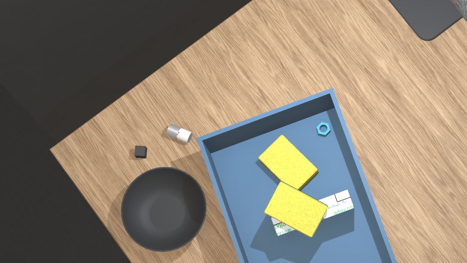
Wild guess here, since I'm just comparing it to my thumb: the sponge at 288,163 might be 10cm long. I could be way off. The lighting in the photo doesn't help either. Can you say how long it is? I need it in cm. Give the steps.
Depth ≈ 441.0 cm
Edge pixels: (269, 146), (307, 183)
Size in the image = √((307 - 269)² + (183 - 146)²) = 53 px
Focal length ≈ 2100 px
Actual size = depth · size in the image / focal length = 441.0 · 53 / 2100 = 11.1 cm
